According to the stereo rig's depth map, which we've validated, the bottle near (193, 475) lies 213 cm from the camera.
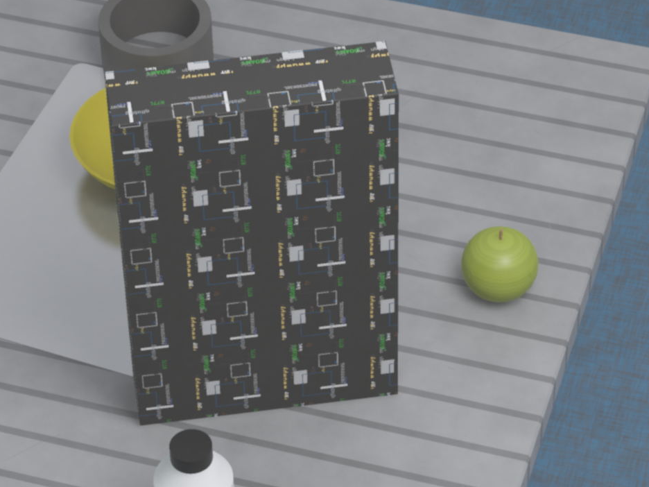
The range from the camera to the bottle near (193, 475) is 213 cm.
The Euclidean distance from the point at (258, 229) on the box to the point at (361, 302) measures 12 cm.
